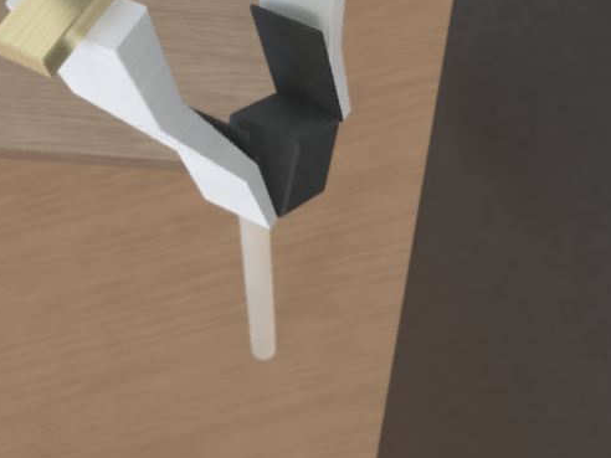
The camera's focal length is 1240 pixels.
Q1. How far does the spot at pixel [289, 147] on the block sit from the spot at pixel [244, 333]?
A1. I'd say 1.156 meters.

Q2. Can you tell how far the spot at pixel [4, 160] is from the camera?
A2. Depth: 1.603 meters.

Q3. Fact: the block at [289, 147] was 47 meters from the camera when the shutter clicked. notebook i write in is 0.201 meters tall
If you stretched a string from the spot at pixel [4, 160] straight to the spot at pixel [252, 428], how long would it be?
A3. It comes to 0.487 meters.

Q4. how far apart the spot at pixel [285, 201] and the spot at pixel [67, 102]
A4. Approximately 0.776 meters.

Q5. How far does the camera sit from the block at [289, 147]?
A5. That 47 meters doesn't fit this picture. I'd estimate 0.345 meters.

